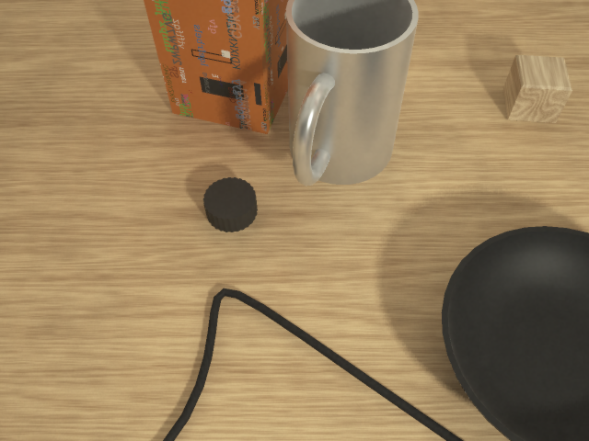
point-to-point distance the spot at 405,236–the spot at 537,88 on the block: 132 millimetres
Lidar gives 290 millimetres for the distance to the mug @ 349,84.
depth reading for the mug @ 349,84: 290 millimetres
